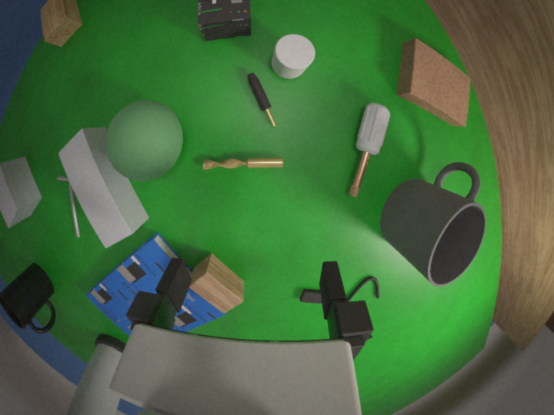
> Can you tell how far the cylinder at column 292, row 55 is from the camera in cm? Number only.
13.9
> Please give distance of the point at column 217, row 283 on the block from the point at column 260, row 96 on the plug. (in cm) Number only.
17.7
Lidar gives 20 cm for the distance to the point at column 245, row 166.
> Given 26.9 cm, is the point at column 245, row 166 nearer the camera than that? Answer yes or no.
yes
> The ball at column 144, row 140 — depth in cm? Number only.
12.4
